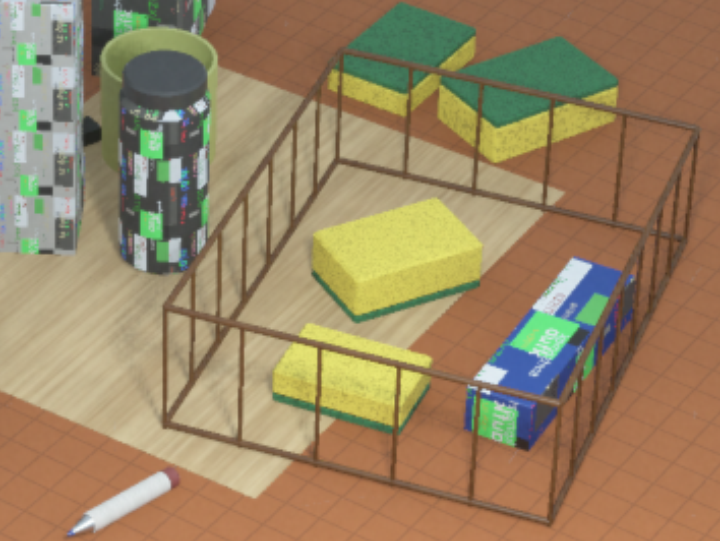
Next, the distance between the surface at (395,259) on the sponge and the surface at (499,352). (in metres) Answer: 0.12
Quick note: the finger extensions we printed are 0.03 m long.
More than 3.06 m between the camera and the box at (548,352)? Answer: nope
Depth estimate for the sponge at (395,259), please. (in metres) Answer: 2.25
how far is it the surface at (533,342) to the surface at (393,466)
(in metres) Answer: 0.14
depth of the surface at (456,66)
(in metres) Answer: 2.5
